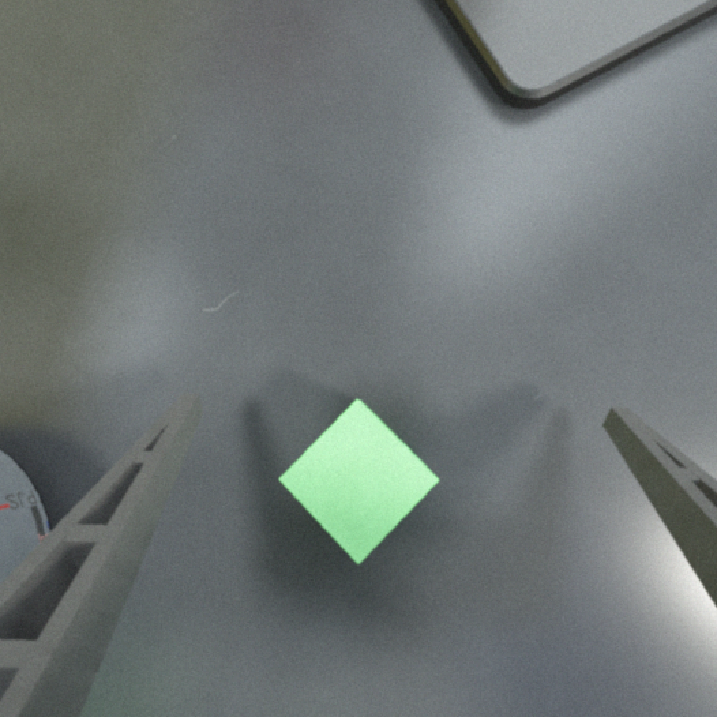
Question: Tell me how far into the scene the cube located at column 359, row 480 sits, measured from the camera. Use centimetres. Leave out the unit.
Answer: 10.1

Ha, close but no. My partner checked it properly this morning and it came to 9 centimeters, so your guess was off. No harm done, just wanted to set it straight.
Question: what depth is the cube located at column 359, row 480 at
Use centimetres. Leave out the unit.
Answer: 9

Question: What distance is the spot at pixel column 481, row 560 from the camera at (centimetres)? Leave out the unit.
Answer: 11

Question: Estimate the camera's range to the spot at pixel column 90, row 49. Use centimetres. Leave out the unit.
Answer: 13.5

